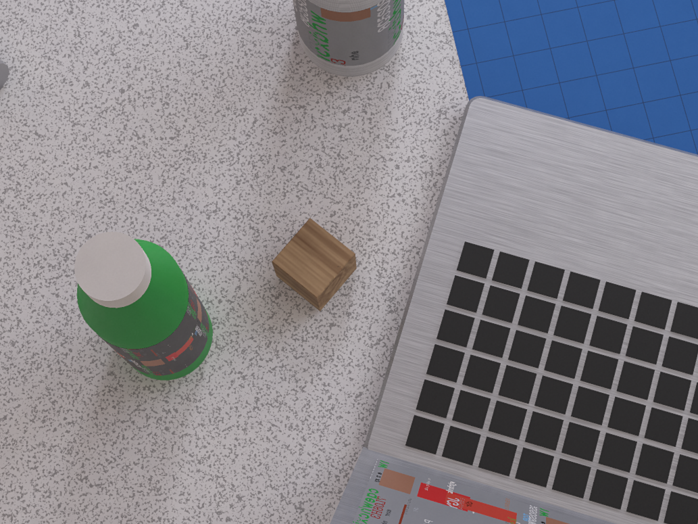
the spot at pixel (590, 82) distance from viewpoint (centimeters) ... 70.3
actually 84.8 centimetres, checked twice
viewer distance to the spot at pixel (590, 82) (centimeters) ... 84.8
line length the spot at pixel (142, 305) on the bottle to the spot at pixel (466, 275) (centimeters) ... 22.5
